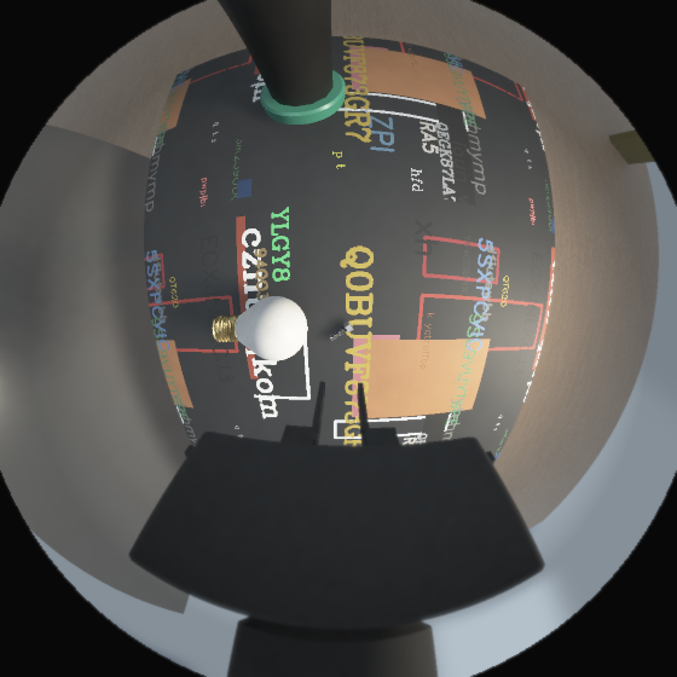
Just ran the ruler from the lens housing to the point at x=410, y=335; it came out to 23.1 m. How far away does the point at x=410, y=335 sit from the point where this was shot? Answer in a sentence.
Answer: Roughly 23.1 centimeters. The 23.1 m figure must have the wrong number or unit.
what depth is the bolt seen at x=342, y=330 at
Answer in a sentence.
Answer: I'd say 22.2 centimeters.
